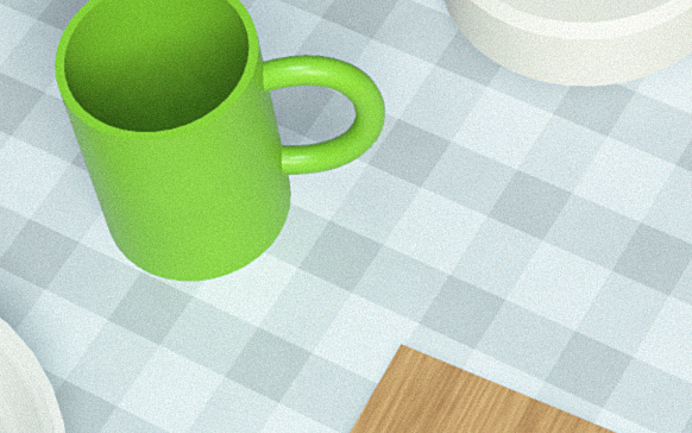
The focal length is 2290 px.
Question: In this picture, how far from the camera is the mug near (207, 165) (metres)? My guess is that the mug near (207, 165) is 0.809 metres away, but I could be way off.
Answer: 0.726 metres

